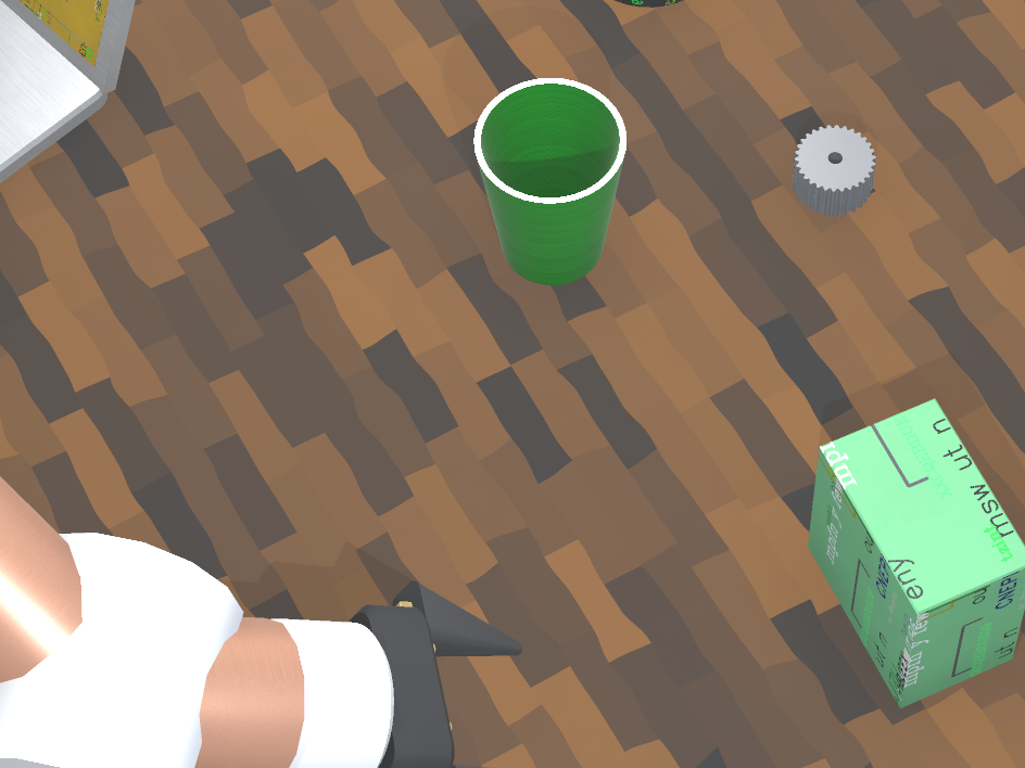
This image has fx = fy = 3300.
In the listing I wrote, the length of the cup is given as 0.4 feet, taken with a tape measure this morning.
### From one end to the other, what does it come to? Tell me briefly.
According to the information above, 0.4 feet.

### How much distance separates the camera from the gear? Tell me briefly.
Depth: 6.4 feet.

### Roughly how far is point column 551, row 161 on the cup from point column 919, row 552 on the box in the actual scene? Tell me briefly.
I get 1.2 feet.

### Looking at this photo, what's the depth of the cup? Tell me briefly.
The depth is 6.4 feet.

